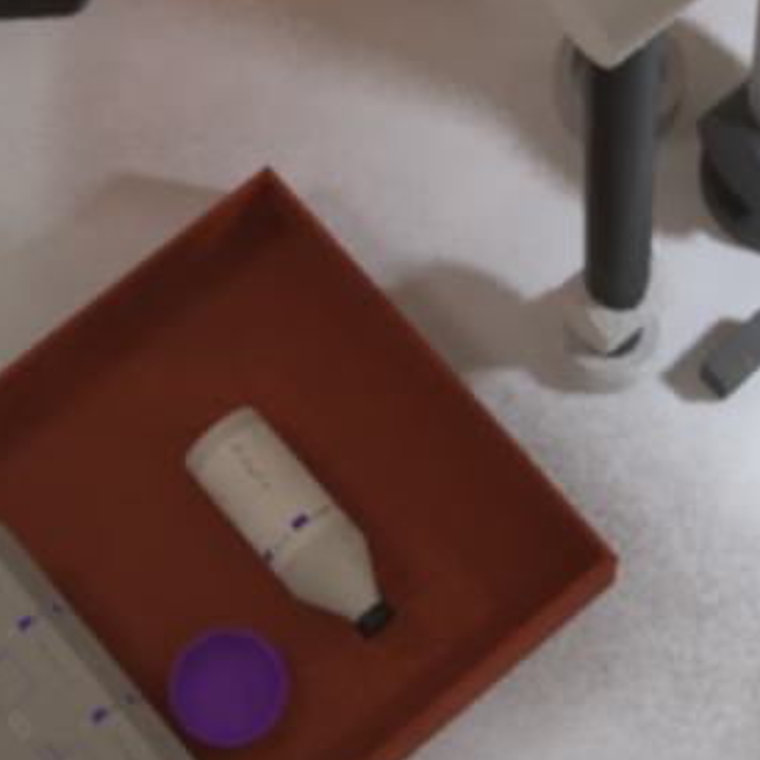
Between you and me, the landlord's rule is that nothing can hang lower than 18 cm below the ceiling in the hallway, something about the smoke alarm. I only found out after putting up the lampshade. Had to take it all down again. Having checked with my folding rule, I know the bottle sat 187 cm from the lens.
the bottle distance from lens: 187 cm
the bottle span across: 6 cm
